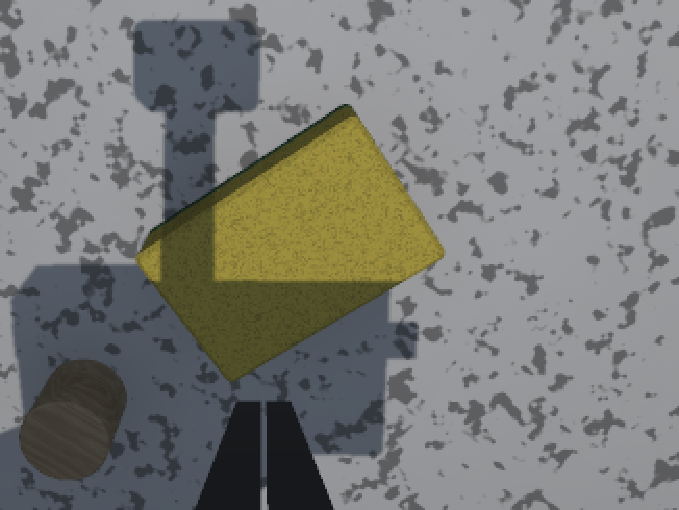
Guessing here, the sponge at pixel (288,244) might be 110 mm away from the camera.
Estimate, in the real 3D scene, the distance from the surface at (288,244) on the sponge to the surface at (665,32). Roughly 168 mm.
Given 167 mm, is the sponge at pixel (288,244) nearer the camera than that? No.
